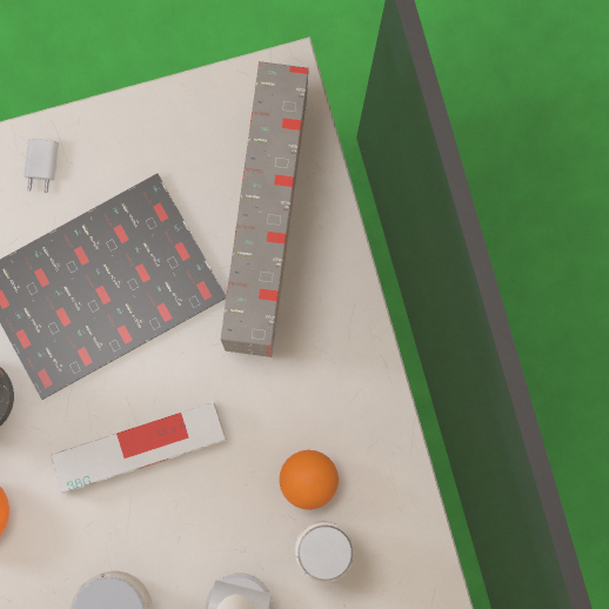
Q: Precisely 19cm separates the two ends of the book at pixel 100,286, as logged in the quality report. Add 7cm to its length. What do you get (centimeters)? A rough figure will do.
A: 26
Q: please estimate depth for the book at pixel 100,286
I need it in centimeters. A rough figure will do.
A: 196
